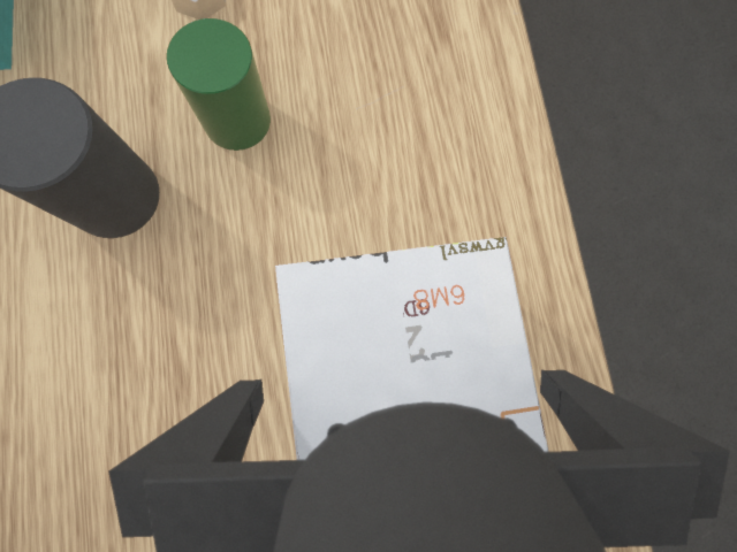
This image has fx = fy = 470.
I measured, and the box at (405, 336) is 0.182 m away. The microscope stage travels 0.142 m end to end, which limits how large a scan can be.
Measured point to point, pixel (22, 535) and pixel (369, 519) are 0.239 m apart.
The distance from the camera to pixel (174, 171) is 0.259 m.
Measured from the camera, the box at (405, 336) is 0.182 m away.
